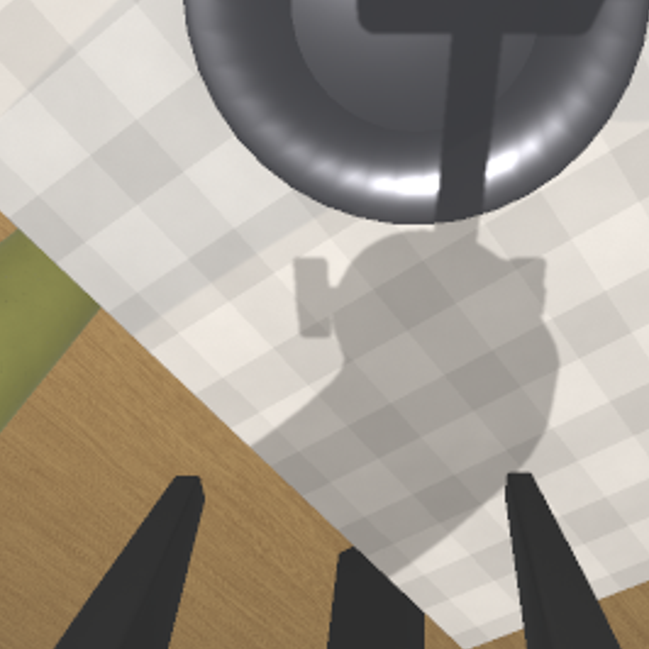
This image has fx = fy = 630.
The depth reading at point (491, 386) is 11 inches.
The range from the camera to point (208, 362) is 12 inches.
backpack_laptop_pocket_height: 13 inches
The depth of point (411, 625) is 53 inches.
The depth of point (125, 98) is 9 inches.
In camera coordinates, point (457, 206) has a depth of 9 inches.
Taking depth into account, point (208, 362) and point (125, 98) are 5 inches apart.
